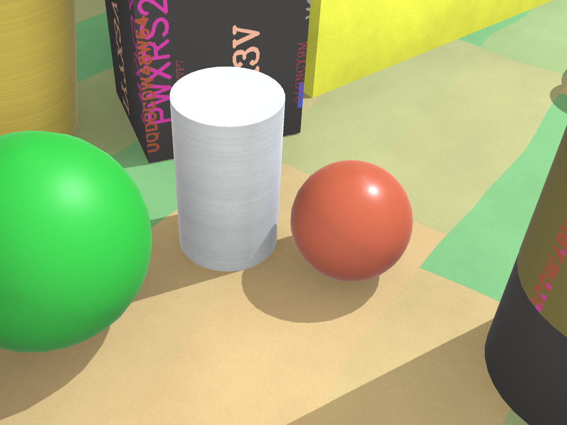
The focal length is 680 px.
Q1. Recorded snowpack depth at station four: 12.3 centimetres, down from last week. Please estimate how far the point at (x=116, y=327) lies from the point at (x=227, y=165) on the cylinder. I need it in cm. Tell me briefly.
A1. Roughly 6.6cm.

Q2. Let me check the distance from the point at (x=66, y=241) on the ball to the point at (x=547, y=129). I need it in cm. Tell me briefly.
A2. Somewhere around 24.5cm.

